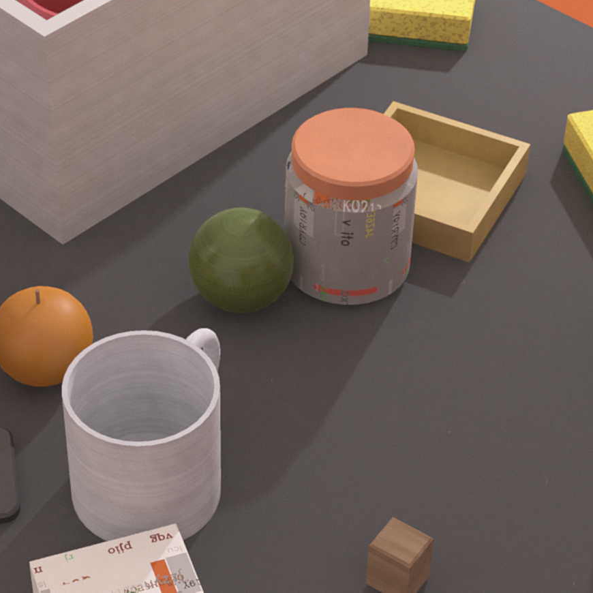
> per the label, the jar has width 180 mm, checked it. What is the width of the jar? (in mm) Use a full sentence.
The jar has a width of 180 mm.
